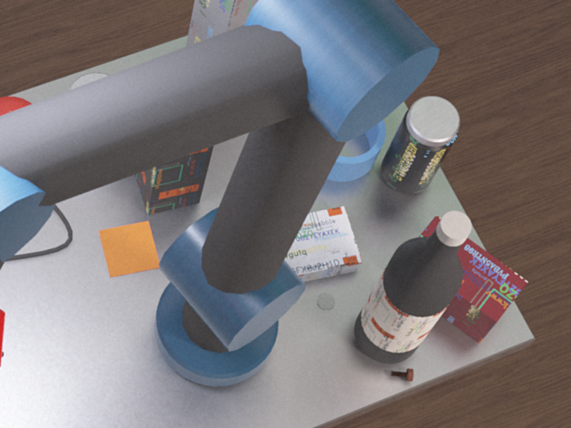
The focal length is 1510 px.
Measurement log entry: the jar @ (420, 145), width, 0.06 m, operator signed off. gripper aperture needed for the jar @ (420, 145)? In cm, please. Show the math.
Actual span ≈ 6.0 cm (your figure)
No estimate is needed, so the answer is 6.0 cm.
